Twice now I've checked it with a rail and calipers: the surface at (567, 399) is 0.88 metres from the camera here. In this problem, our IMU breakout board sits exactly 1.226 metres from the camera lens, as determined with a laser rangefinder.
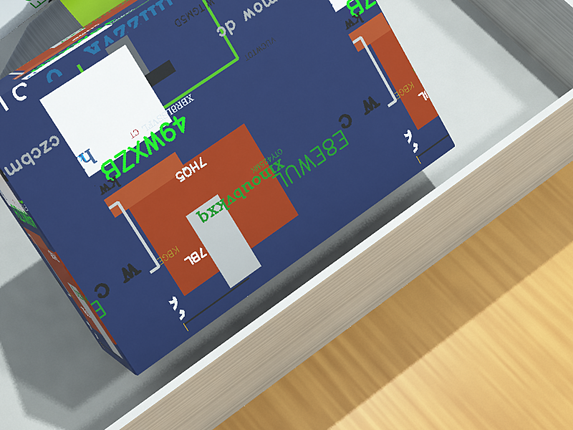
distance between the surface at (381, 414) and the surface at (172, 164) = 0.215 metres.
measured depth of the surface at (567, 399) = 0.88 metres.
